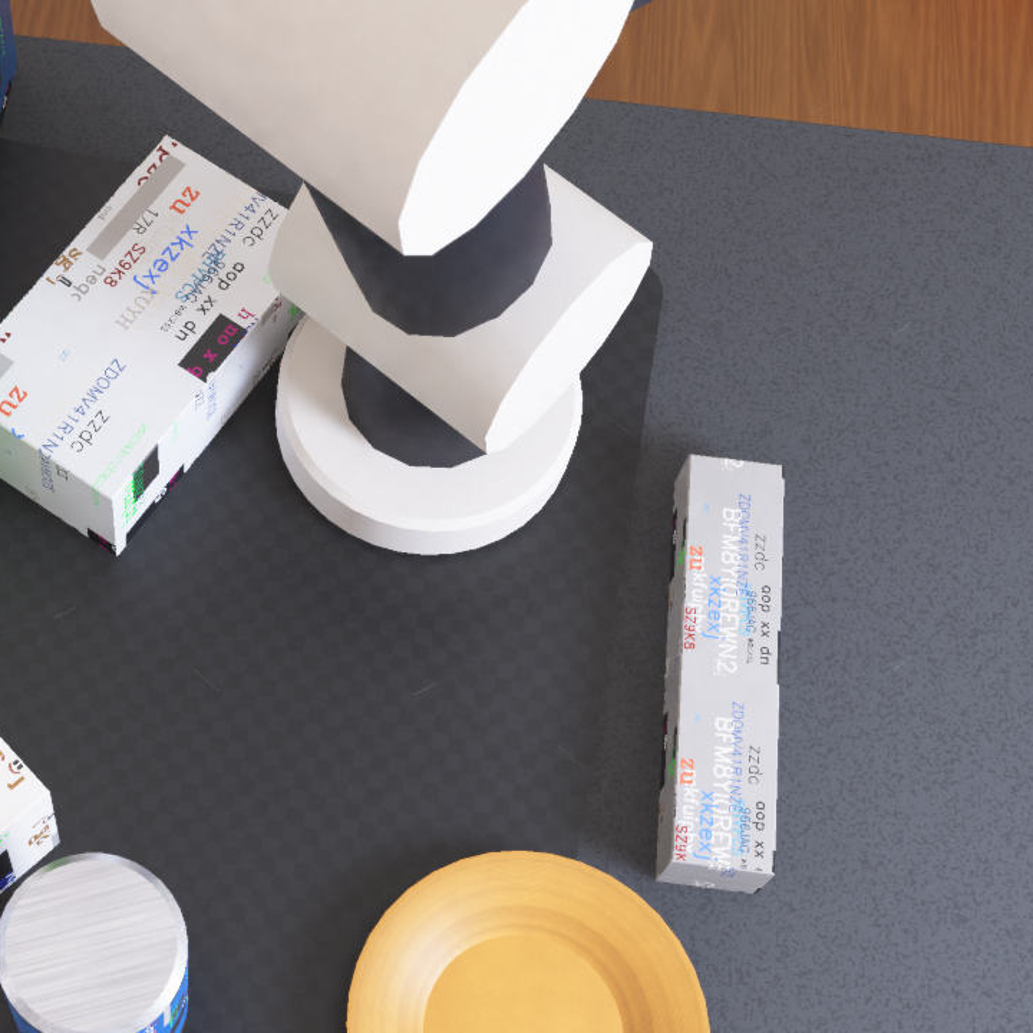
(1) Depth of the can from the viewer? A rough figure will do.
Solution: 81cm
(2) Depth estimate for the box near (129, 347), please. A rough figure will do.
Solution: 97cm
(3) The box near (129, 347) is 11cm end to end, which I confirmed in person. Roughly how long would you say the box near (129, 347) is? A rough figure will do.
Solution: 11cm
